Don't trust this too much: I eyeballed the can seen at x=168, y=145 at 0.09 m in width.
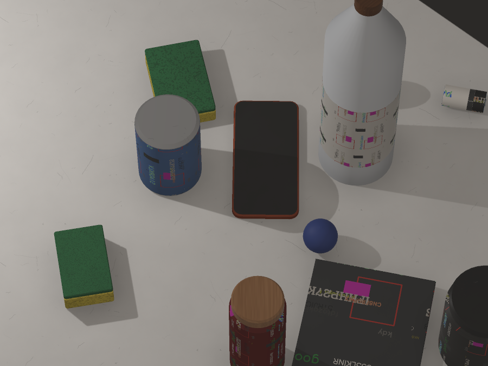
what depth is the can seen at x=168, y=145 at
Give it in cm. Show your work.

True size ≈ 7.2 cm
Edges: (136, 146), (200, 143)
Size in the image = √((200 − 136)² + (146 − 143)²) = 64 px
Focal length ≈ 2010 px
Distance = focal length × true size / size in the image = 2010 × 7.2 / 64 = 226.1 cm
